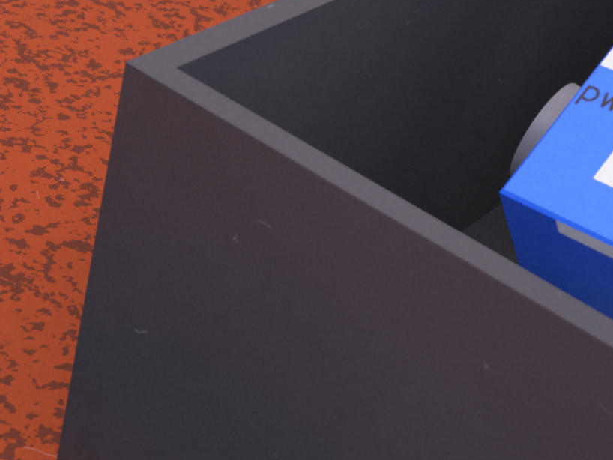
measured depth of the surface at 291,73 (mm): 320
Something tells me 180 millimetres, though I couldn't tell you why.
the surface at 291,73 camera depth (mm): 320
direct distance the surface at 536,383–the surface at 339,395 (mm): 43
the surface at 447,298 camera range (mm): 253
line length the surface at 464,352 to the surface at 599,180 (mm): 62
